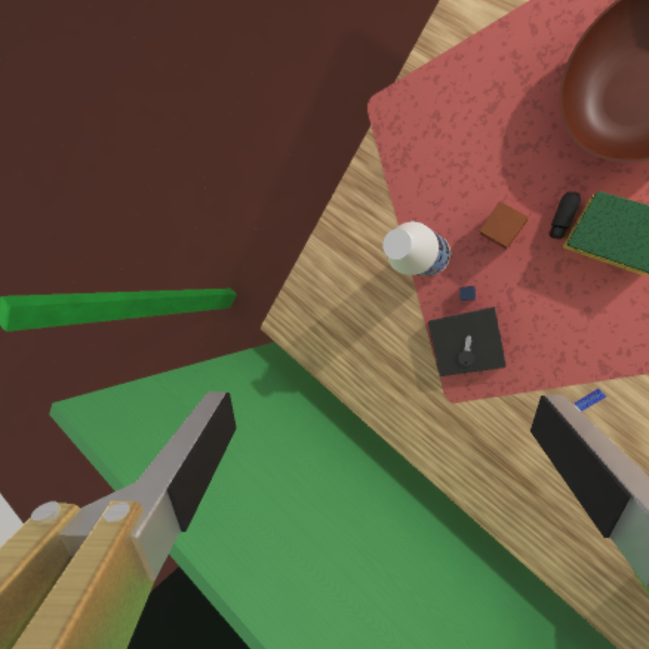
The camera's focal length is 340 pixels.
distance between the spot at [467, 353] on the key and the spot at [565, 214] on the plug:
21 centimeters
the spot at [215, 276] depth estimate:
186.5 centimeters
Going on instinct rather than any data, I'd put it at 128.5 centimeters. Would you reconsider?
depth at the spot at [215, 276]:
186.5 centimeters
